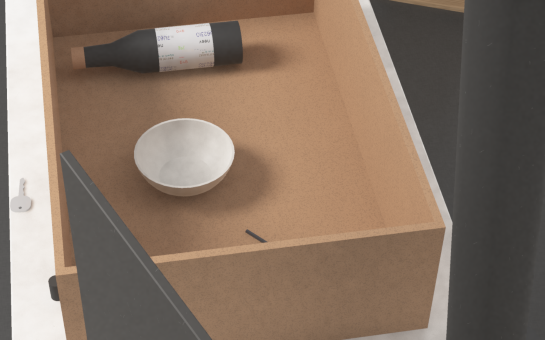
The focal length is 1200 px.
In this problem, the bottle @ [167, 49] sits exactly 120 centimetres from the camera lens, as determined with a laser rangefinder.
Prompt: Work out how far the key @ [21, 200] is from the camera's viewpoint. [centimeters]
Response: 109.8

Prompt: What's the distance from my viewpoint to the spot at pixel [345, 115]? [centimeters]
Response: 118.9

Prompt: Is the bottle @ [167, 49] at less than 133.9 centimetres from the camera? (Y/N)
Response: Y

